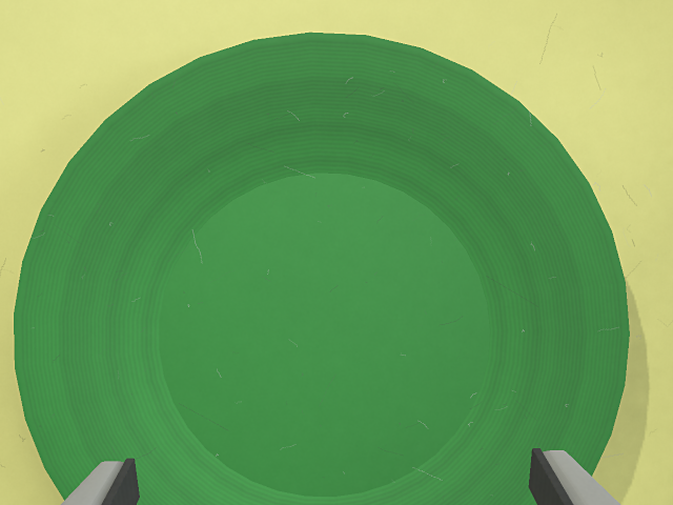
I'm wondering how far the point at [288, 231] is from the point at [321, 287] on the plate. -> 3 centimeters.
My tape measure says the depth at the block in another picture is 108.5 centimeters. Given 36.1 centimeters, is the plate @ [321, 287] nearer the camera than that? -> Yes.
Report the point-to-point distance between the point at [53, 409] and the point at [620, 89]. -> 29.5 centimeters.
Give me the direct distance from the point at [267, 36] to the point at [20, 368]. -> 18.2 centimeters.
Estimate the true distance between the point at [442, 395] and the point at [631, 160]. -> 14.2 centimeters.
